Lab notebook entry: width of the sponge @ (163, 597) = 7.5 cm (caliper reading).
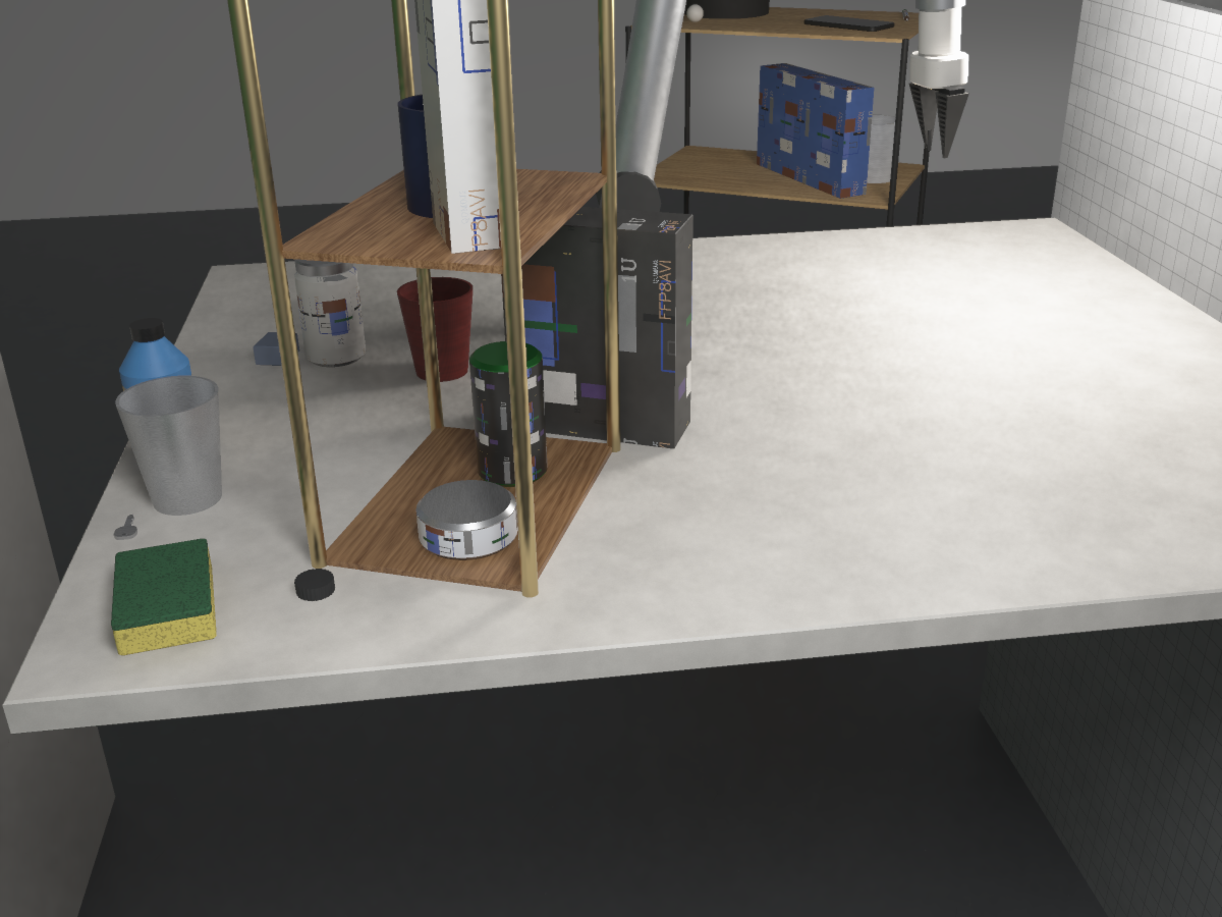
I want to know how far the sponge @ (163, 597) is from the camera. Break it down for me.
Real size ≈ 7.5 cm, as given
Opposite edges: (112, 605), (213, 588)
Size in the image = √((213 − 112)² + (605 − 588)²) = 102 px
Focal length ≈ 1250 px
Depth = focal length × real size ÷ size in the image = 1250 × 7.5 ÷ 102 = 91.9 cm
